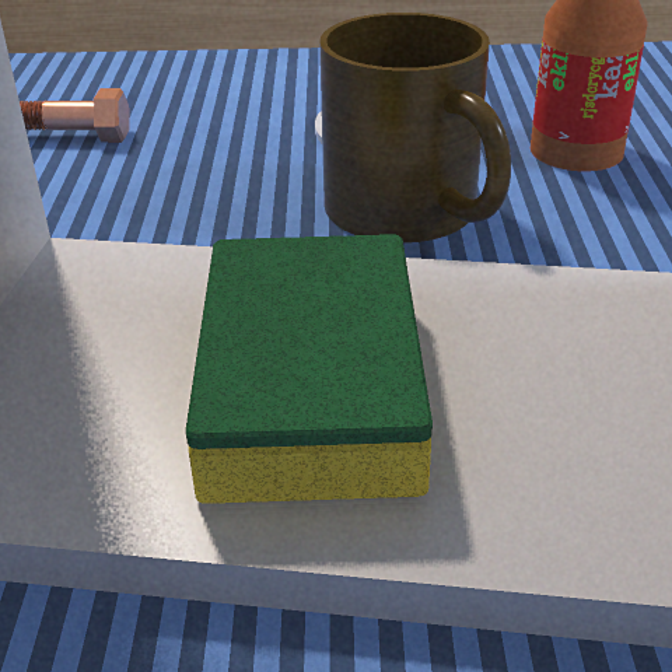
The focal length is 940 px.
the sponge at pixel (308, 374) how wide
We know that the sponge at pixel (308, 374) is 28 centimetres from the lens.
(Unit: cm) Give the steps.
Distance ≈ 28.0 cm (given)
Edges: (194, 372), (421, 364)
Size in the image = sqrt((421 - 194)^2 + (372 - 364)^2) = 227 px
True size = distance * size in the image / focal length = 28.0 * 227 / 940 = 6.8 cm
